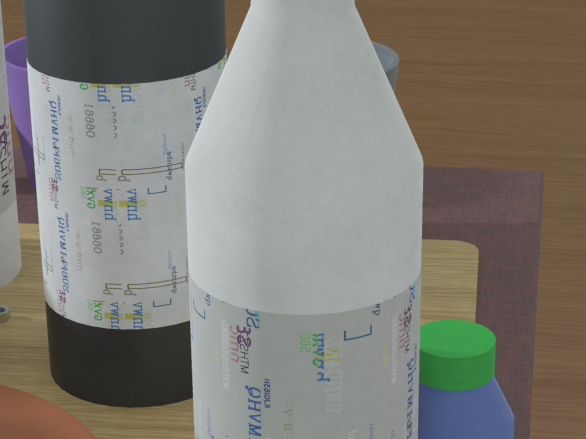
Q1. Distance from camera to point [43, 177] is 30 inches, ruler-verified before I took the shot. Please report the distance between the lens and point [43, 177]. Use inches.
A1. 30 inches

